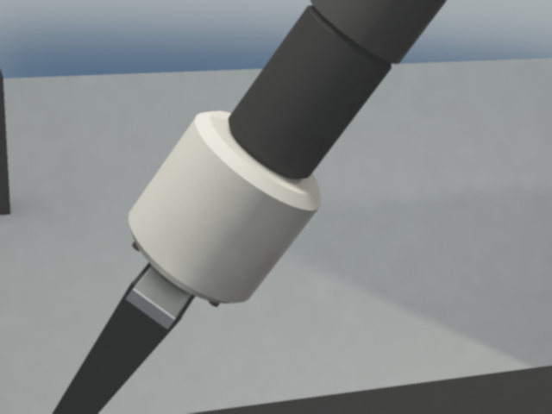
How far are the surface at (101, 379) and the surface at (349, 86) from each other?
about 0.162 meters
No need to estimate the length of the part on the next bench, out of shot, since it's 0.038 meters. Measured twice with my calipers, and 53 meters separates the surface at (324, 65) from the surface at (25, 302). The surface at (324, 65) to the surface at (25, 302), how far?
Roughly 2.392 meters. The 53 meters figure must have the wrong number or unit.
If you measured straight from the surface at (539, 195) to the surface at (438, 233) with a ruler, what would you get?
about 0.532 meters
